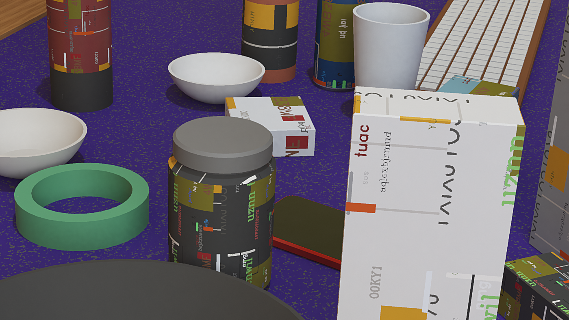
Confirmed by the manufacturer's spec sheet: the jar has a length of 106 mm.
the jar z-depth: 666 mm
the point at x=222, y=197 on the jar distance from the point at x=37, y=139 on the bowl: 312 mm
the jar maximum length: 106 mm
